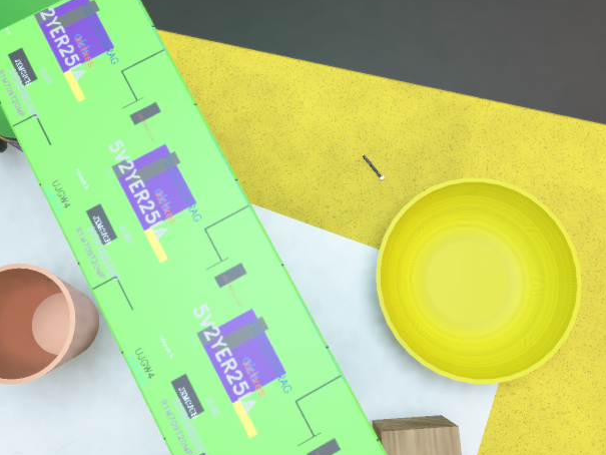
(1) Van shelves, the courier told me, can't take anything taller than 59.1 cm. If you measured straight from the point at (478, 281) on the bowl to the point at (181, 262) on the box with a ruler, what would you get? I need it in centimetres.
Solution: 33.2
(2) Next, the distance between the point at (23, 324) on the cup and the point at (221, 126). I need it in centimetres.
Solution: 20.2
